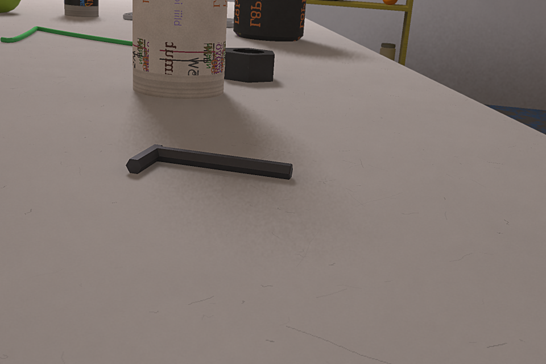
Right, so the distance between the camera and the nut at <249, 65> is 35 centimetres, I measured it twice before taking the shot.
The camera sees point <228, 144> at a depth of 22.7 centimetres.
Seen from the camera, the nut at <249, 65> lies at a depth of 35 centimetres.
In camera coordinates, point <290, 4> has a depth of 56.4 centimetres.
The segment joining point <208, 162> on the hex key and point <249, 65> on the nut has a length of 16.5 centimetres.
